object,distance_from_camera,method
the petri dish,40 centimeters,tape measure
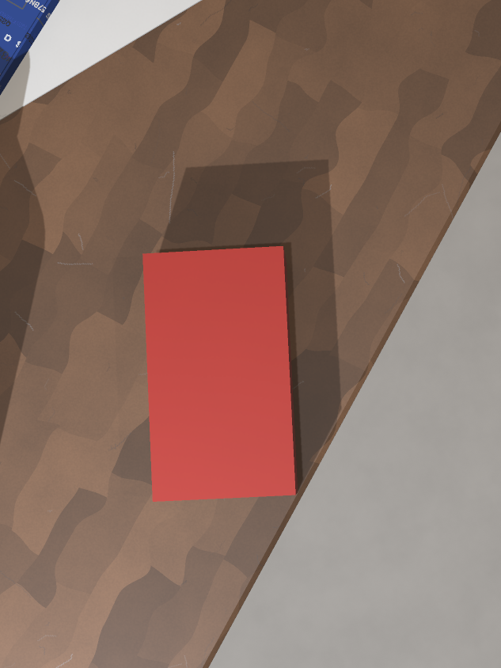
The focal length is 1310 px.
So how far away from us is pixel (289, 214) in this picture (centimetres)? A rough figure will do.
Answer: approx. 52 centimeters
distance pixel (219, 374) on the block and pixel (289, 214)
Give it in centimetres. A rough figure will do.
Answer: approx. 8 centimeters
